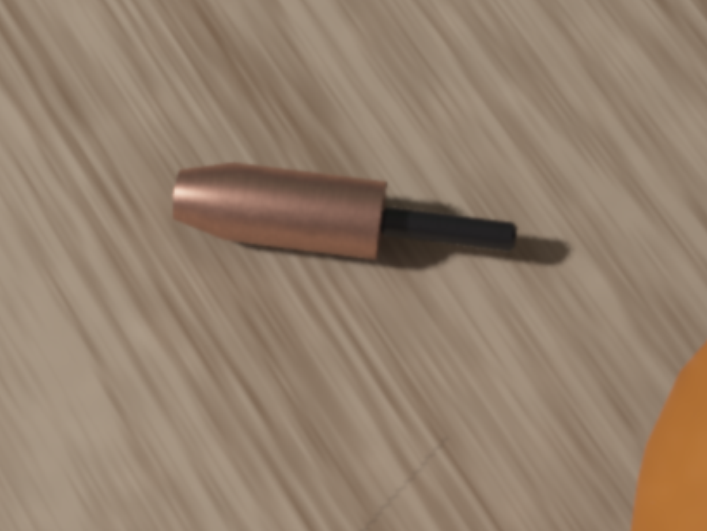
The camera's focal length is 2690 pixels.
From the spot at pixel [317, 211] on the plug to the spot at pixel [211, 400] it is 28 mm.
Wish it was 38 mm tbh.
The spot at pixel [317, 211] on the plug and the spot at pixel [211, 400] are 28 mm apart.
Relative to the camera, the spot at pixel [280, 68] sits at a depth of 377 mm.
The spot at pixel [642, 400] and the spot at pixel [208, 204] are 62 mm apart.
